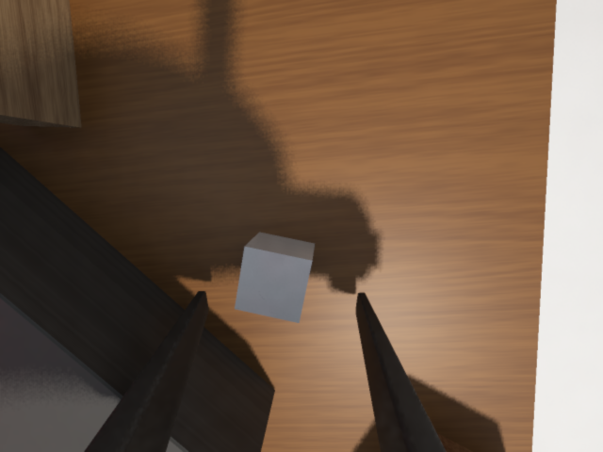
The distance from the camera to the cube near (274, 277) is 13.2 cm.
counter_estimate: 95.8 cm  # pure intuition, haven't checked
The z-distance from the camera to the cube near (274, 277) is 13.2 cm.
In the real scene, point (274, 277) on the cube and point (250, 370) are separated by 7.4 cm, point to point.
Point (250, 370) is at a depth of 17.3 cm.
